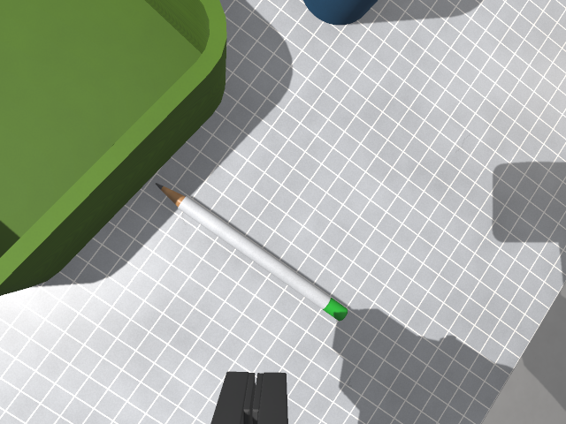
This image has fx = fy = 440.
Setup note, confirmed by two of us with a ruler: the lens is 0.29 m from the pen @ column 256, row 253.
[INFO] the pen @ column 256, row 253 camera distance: 0.29 m.
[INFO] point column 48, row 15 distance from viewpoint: 0.285 m.
